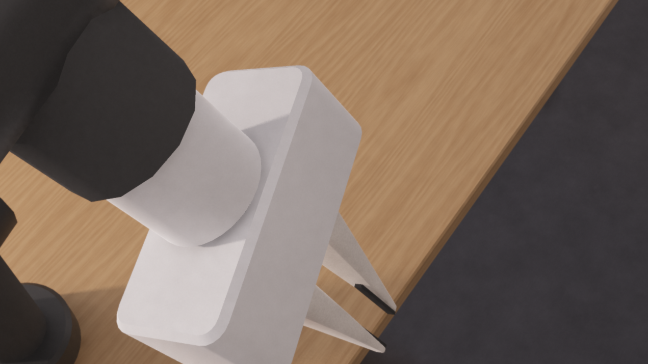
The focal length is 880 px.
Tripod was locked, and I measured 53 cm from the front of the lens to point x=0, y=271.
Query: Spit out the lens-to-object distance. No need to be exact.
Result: 53 cm
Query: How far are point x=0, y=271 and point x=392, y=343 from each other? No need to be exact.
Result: around 87 cm
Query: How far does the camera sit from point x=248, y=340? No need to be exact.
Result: around 25 cm
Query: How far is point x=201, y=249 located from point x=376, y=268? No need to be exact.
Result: around 40 cm
